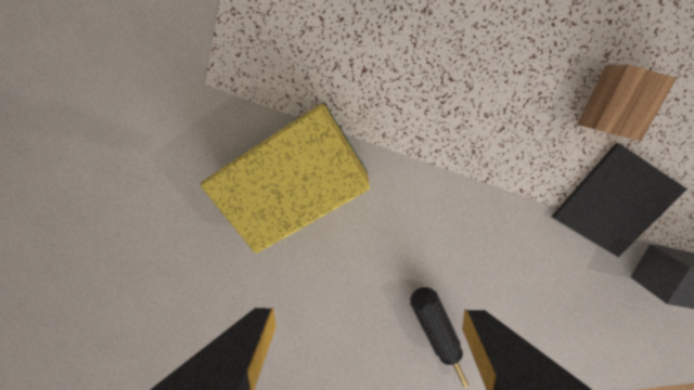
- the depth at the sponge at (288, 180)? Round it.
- About 20 cm.
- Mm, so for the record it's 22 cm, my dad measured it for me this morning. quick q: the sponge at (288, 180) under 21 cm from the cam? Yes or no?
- No.
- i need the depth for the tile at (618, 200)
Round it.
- About 25 cm.
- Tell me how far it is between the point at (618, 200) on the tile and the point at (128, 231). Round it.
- About 40 cm.
